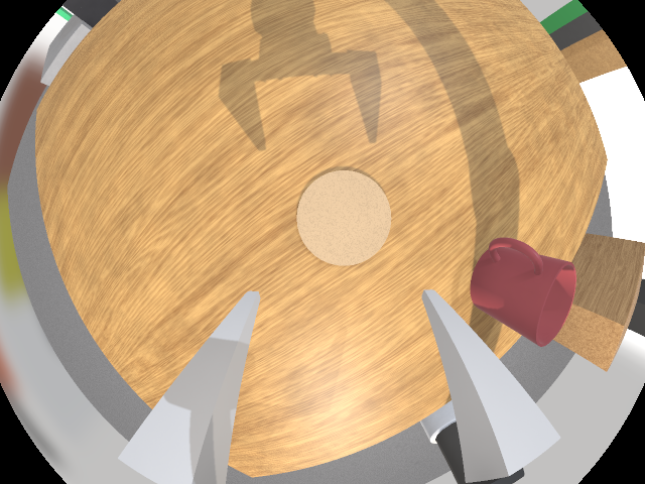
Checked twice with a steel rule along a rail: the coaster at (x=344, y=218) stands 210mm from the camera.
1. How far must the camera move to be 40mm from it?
170mm
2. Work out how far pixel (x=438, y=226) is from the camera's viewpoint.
about 220mm
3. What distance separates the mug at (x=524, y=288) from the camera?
about 144mm
